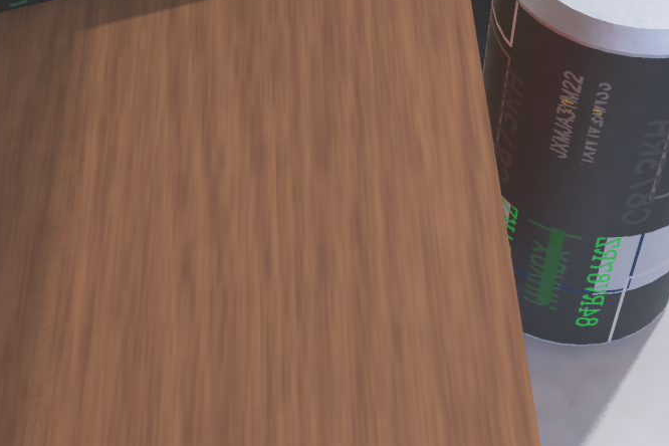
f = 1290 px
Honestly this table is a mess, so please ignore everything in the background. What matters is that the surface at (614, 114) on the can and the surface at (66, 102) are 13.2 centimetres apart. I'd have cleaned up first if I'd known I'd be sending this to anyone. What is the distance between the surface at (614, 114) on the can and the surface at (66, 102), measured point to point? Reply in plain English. It comes to 13.2 centimetres.
